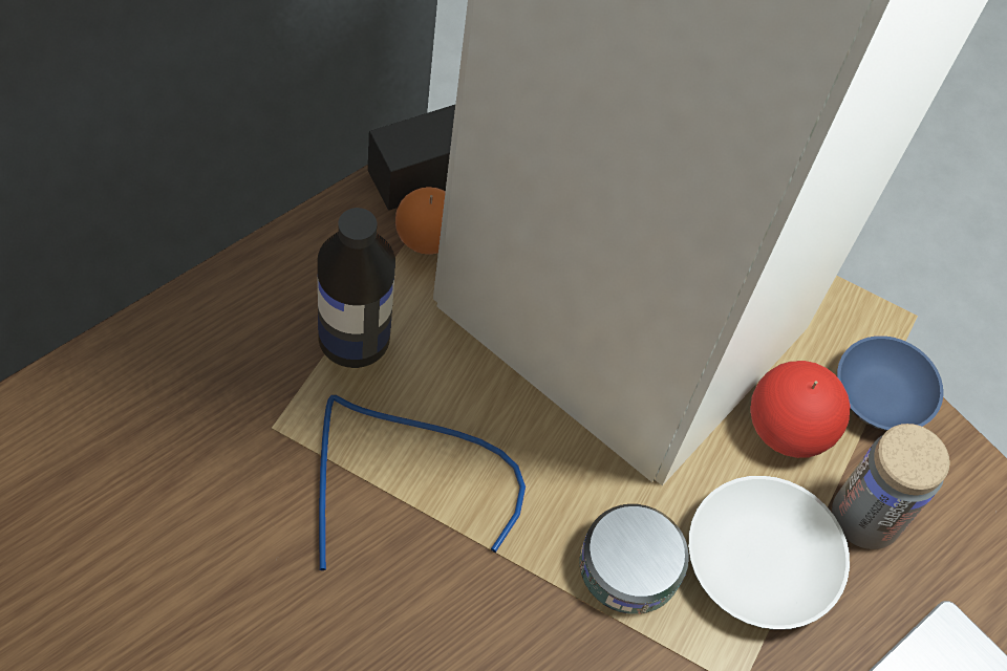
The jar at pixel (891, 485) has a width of 58 millimetres.
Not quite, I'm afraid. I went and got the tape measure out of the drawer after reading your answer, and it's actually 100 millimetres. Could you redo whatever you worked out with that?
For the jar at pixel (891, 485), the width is 100 millimetres.
